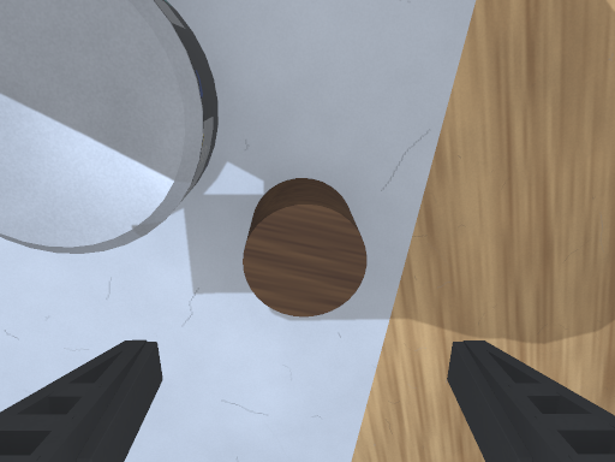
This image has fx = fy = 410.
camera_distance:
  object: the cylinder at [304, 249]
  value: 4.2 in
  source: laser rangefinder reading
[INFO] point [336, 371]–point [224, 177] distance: 3.3 in
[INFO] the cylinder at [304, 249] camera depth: 4.2 in
